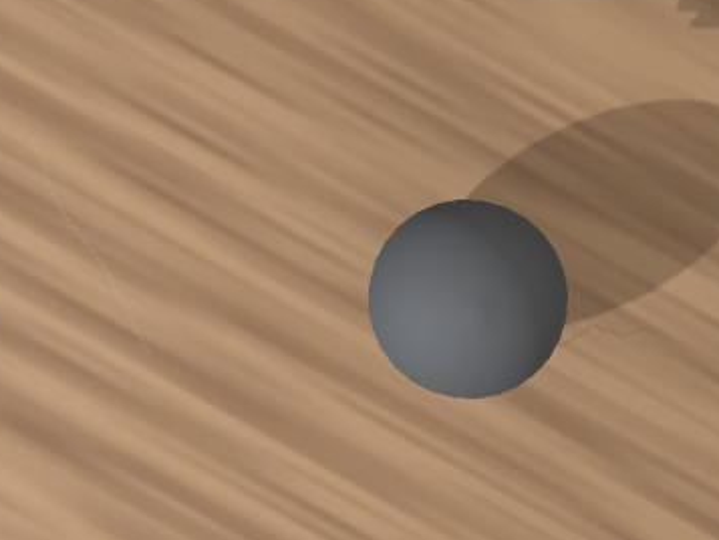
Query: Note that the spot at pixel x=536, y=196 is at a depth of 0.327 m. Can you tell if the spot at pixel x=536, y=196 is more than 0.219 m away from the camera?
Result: yep
